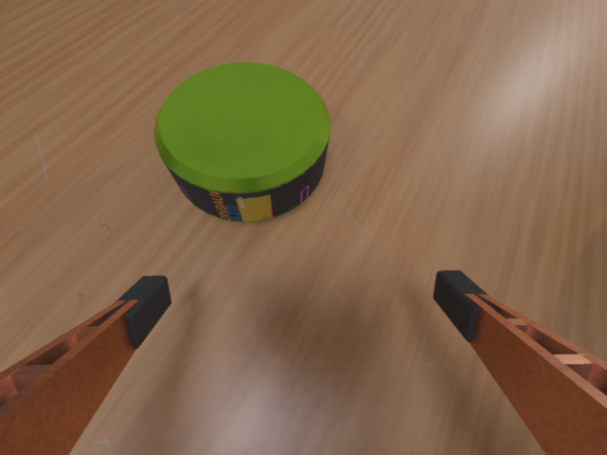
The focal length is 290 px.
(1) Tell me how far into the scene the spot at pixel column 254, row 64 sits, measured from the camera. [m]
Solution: Roughly 0.154 m from the viewpoint.
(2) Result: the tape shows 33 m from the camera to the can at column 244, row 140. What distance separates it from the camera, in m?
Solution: That 33 m doesn't fit this picture. I'd estimate 0.13 m.
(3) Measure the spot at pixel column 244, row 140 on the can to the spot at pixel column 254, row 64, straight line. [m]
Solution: 0.054 m or so.
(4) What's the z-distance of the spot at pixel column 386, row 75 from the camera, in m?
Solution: Approximately 0.209 m.
